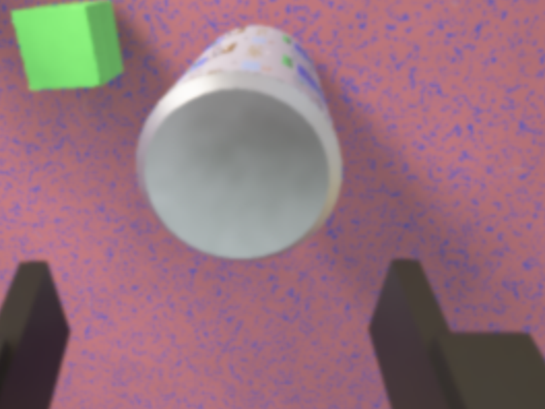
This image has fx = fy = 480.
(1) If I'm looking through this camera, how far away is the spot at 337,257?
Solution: 12 in
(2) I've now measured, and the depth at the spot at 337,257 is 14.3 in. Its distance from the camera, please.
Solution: 14.3 in
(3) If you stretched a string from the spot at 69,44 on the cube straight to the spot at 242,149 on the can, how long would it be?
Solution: 5.8 in
